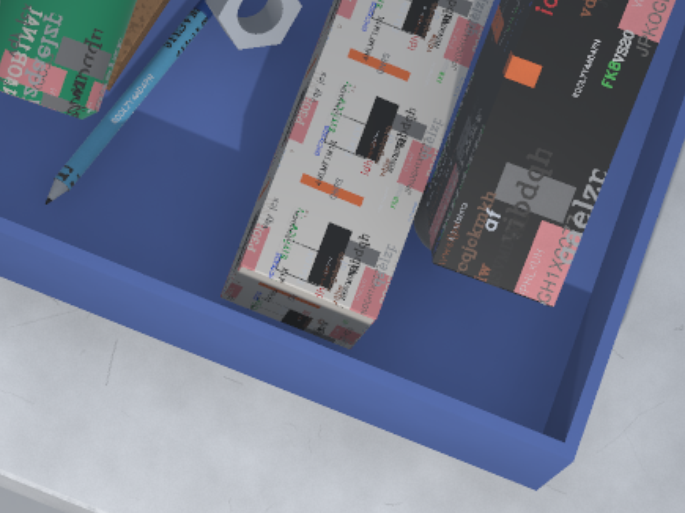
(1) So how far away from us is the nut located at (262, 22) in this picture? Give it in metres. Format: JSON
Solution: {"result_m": 1.8}
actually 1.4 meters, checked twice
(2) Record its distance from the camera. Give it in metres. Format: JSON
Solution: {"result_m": 1.4}
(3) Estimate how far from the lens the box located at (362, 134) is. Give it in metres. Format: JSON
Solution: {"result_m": 1.4}
